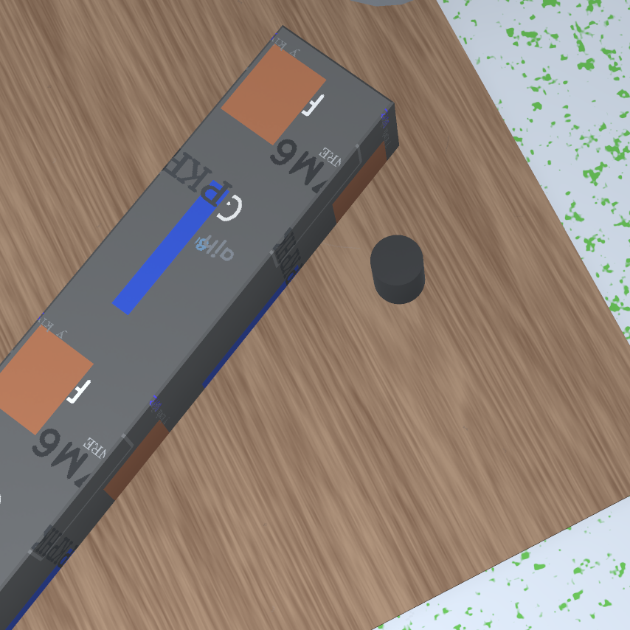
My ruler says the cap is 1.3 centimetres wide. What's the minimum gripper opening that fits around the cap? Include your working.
Real span ~ 1.3 cm (from the question)
Answer: 1.3 cm
